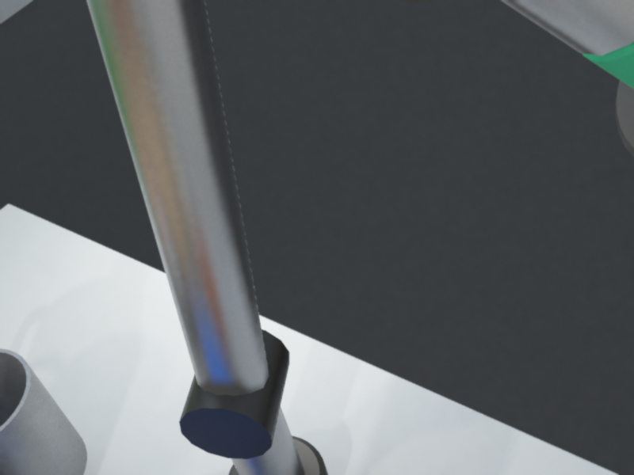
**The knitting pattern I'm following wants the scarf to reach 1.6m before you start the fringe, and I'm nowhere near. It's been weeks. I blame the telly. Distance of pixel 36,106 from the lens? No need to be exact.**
about 2.51m

